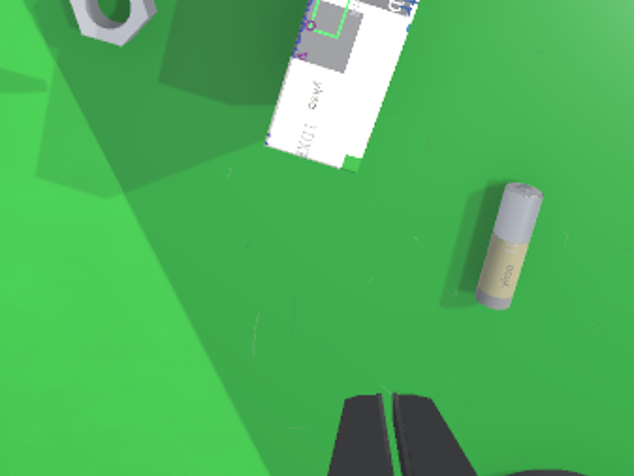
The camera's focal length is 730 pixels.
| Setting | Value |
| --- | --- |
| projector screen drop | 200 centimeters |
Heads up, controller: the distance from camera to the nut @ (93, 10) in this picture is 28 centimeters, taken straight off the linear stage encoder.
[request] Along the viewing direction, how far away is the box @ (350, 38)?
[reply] approx. 21.2 centimeters
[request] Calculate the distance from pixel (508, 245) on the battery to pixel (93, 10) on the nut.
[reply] approx. 19.3 centimeters
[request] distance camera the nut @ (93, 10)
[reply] 28 centimeters
